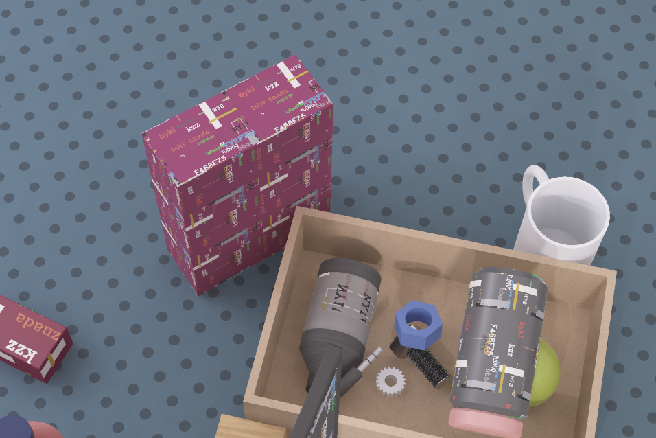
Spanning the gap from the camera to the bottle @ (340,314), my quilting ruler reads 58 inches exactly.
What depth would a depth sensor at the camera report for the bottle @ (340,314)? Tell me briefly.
That's 58 inches.
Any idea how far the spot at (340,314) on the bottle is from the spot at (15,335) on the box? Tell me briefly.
It comes to 15.6 inches.
